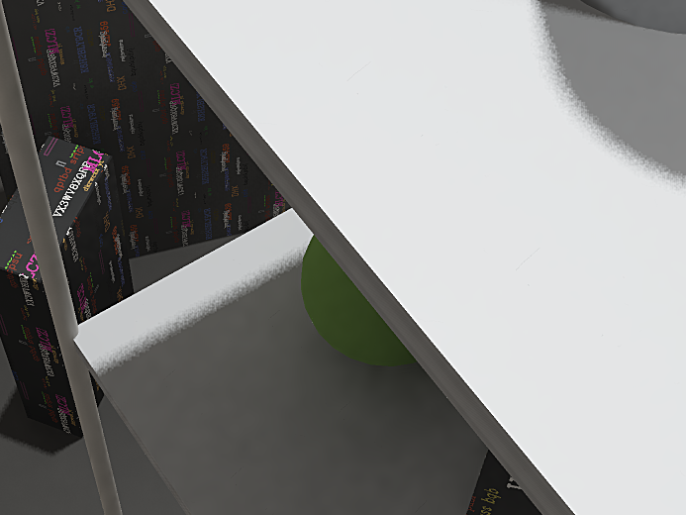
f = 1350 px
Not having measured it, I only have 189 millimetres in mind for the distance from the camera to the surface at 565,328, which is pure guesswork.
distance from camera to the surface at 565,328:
234 millimetres.
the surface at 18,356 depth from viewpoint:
780 millimetres.
